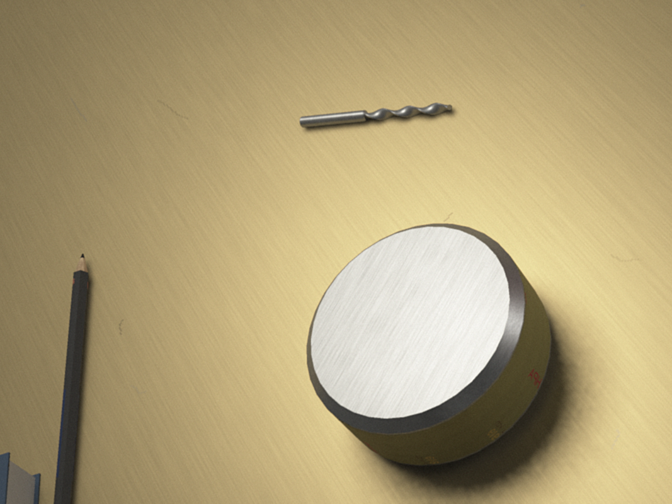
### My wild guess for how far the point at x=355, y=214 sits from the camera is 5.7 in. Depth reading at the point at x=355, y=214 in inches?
24.9 in

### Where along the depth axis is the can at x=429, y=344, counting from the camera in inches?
21.2 in

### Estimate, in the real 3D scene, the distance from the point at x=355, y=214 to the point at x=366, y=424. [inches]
4.9 in

